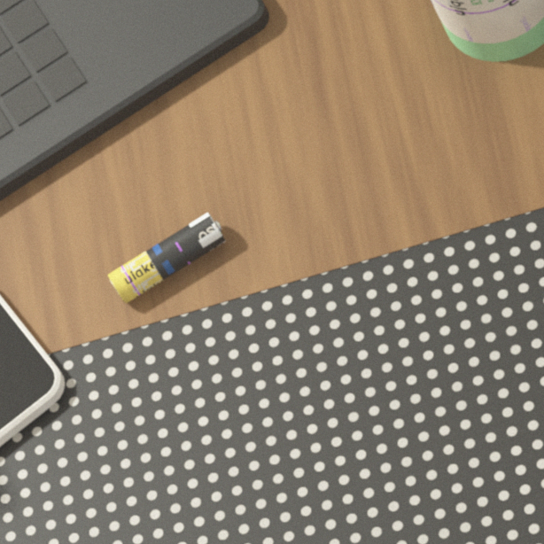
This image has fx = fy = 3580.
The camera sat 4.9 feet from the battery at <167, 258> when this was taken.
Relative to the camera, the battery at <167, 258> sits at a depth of 4.9 feet.
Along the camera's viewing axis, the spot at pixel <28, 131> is 5.1 feet out.
